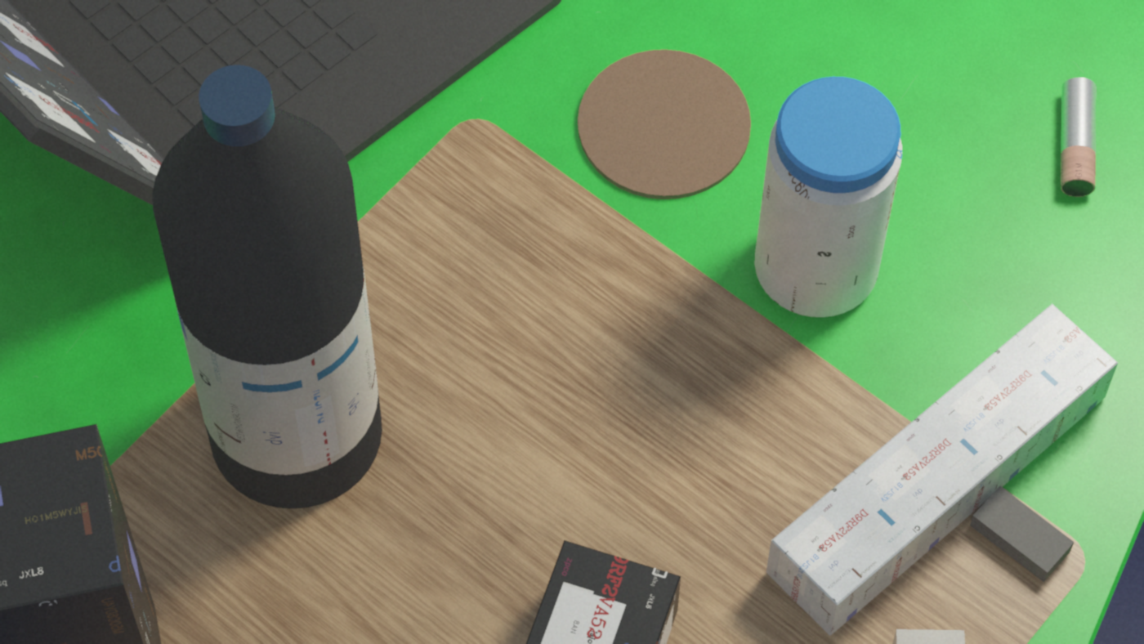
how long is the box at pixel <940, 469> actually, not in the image 0.7 ft
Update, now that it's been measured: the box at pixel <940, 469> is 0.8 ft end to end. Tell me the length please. 0.8 ft
